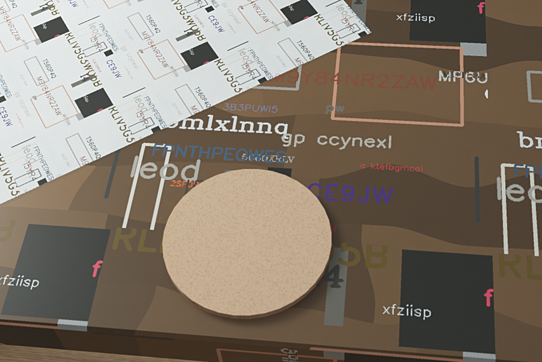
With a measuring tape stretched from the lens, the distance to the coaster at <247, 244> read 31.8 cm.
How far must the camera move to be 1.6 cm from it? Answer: 30.2 cm.
